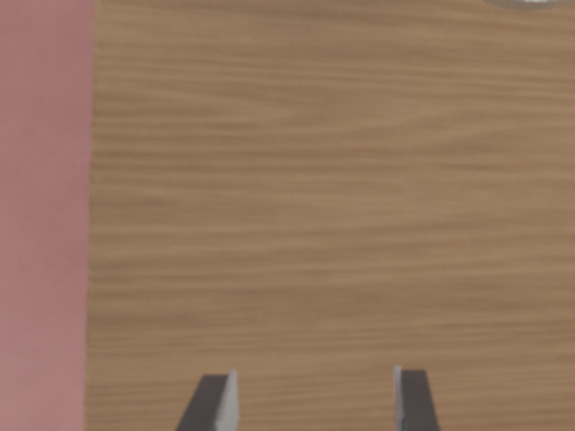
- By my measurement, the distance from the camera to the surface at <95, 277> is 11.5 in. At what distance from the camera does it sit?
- 11.5 in
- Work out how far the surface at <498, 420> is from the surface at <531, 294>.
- 2.5 in
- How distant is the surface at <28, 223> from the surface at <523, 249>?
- 29.5 in
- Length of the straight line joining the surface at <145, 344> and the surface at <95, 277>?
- 1.3 in
